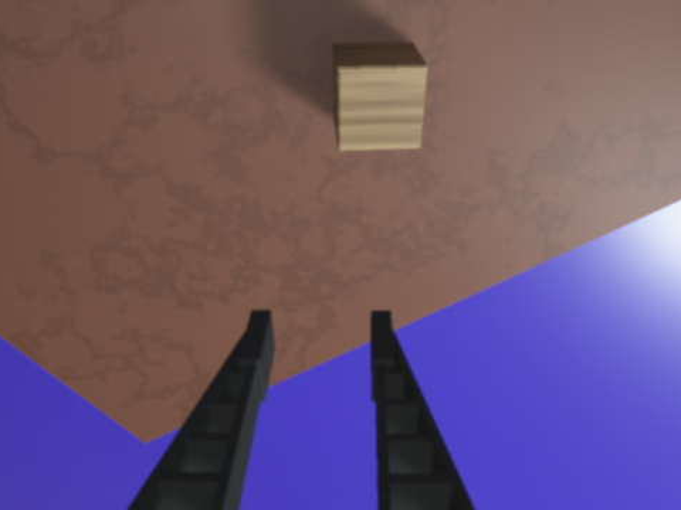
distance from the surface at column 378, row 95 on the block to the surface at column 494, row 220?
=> 12.5cm
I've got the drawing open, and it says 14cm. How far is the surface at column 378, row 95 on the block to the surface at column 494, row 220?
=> 14cm
